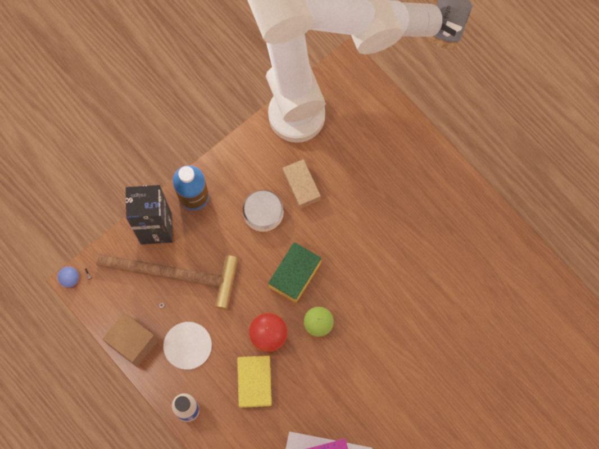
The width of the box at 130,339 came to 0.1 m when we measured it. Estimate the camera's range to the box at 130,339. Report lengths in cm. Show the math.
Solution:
Real size = 10.0 cm (from the question)
Edge pixels: (113, 325), (148, 353)
Apparent size = sqrt((148 - 113)^2 + (353 - 325)^2) = 45 px
Focal length: about 1210 px
Distance = focal length * real size / apparent size = 1210 * 10.0 / 45 = 268.9 cm
